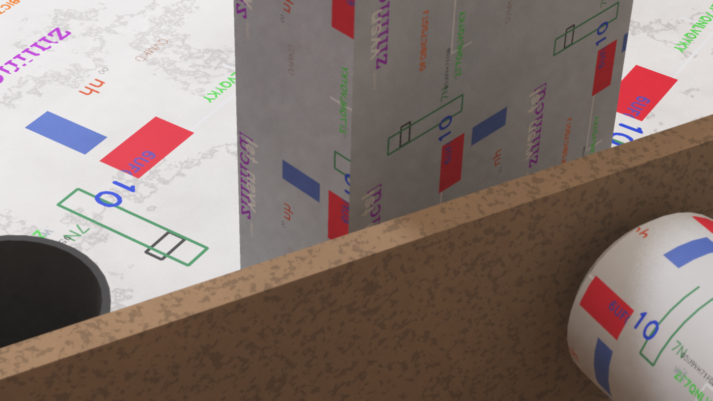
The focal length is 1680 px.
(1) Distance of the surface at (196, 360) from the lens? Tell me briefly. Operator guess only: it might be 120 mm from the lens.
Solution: It's roughly 557 mm from the lens.
